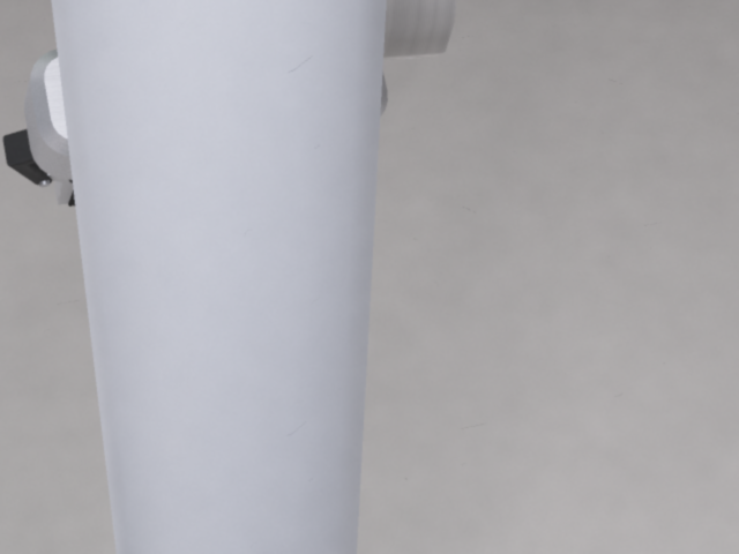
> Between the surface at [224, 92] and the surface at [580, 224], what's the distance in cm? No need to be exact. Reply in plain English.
It comes to 94 cm.
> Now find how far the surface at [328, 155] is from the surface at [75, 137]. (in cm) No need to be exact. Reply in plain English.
About 5 cm, straight-line.
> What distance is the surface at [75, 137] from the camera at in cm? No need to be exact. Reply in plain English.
The depth is 27 cm.
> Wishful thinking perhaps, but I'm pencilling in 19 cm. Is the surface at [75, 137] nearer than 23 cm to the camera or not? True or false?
false
